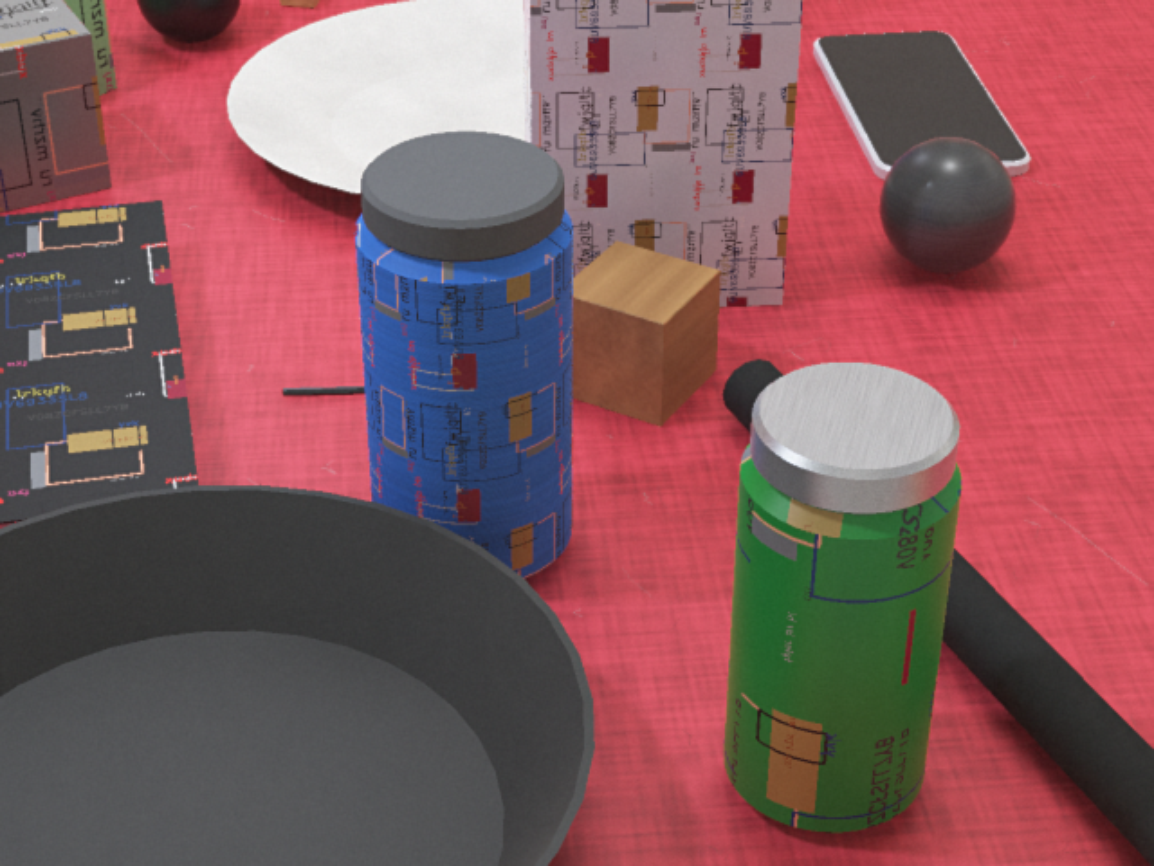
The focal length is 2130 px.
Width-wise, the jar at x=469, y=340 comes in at 69 millimetres.
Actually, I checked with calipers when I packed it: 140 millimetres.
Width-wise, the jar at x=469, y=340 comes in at 140 millimetres.
